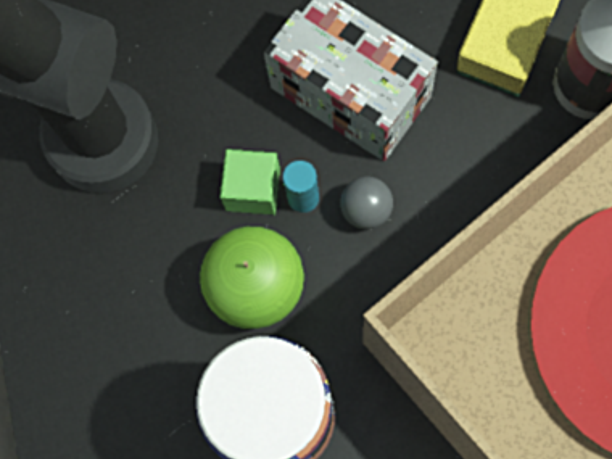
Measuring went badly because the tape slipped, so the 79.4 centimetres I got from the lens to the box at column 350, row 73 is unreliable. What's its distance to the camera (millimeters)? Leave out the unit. 777
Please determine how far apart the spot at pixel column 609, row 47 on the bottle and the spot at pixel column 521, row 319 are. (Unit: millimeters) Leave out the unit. 224
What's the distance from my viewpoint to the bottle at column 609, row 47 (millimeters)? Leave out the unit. 724
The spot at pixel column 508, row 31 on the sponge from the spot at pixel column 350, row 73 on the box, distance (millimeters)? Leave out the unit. 146
